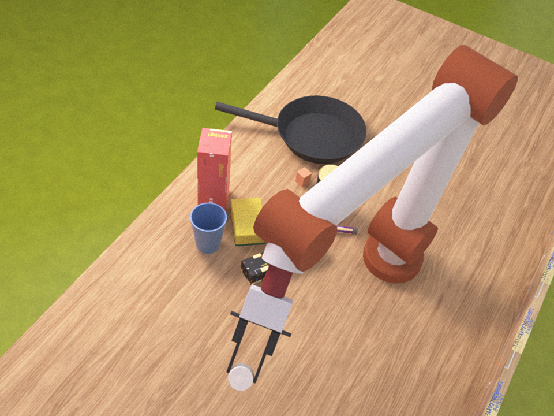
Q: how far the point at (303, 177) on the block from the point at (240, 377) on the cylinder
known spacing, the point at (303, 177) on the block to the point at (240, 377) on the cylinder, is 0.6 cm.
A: That 0.6 cm doesn't fit this picture. I'd estimate 0.6 m.
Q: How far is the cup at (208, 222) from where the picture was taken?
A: 1.59 m
